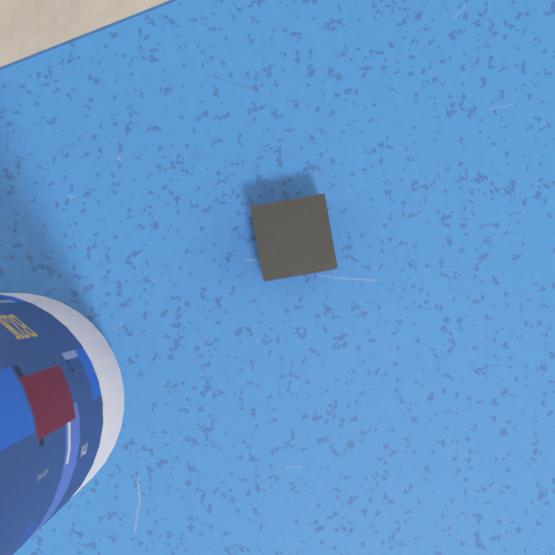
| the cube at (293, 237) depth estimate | 31 cm. |
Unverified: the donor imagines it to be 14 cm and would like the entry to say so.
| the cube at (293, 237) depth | 31 cm. |
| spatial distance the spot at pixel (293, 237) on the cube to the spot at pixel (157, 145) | 7 cm. |
